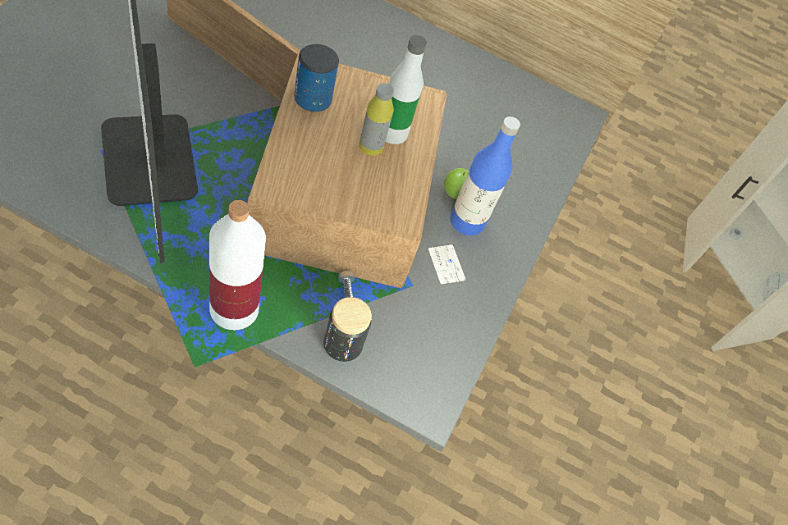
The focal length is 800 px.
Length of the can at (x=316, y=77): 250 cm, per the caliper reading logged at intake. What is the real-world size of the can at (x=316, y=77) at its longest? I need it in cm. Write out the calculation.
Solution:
250 cm can't be right, so I'll go by the picture.
Depth ≈ 149.5 cm
Edge pixels: (312, 111), (320, 44)
Span in pixels = sqrt((320 - 312)^2 + (111 - 44)^2) = 67 px
Physical span = depth * span in pixels / focal length = 149.5 * 67 / 800 = 12.5 cm
